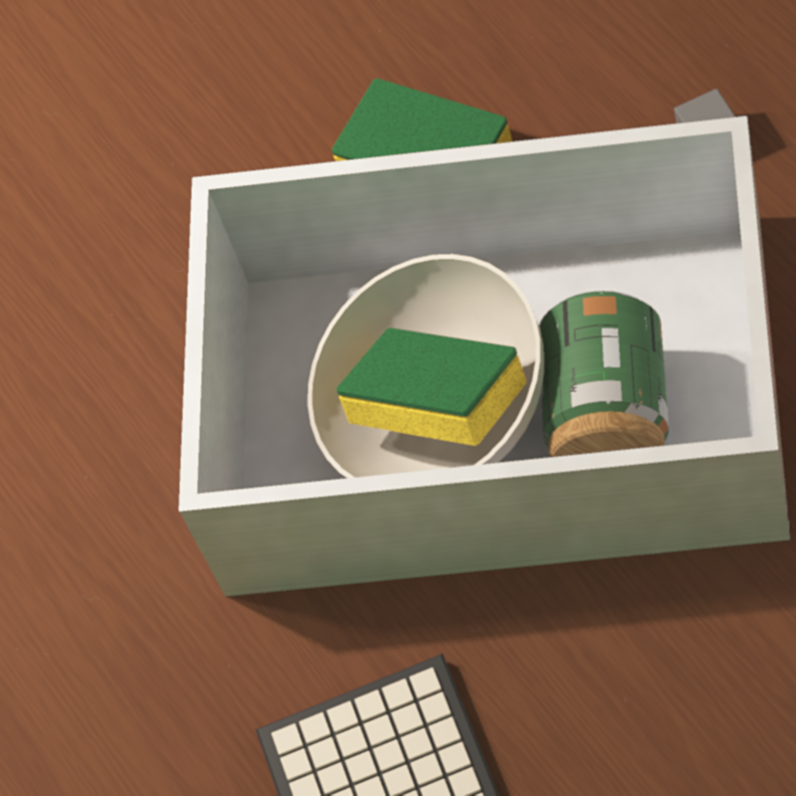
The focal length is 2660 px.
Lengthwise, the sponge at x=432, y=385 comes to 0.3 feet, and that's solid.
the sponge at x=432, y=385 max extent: 0.3 feet.
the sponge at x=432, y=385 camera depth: 4.7 feet.
